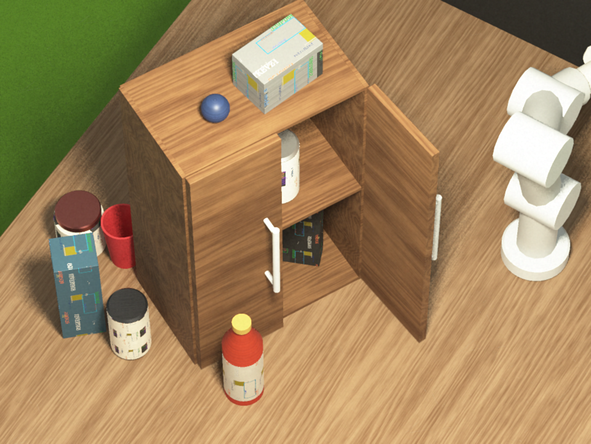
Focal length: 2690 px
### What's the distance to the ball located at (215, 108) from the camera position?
Roughly 391 cm.

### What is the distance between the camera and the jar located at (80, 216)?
Roughly 438 cm.

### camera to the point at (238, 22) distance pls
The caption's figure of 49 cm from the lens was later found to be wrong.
Roughly 472 cm.

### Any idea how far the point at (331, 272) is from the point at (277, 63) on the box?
Roughly 61 cm.

